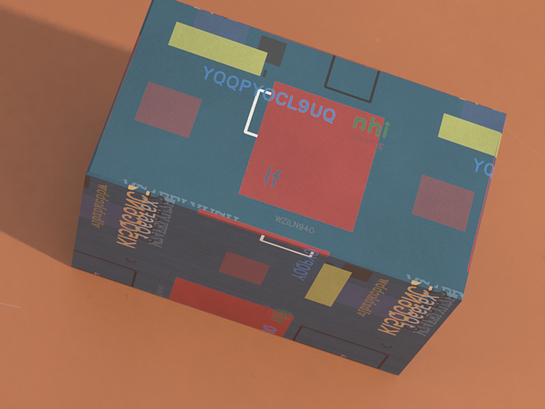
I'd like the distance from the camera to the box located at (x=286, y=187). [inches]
Roughly 17.7 inches.
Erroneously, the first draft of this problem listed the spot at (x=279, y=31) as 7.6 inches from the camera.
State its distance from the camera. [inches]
Roughly 22.1 inches.
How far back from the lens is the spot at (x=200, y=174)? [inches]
Roughly 17.5 inches.
